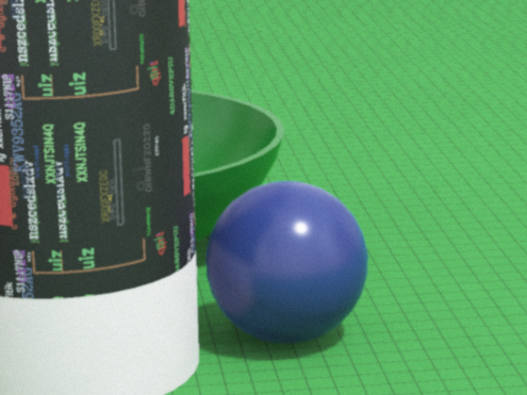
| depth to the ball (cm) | 56.3 |
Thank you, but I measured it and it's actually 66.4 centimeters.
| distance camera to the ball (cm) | 66.4 |
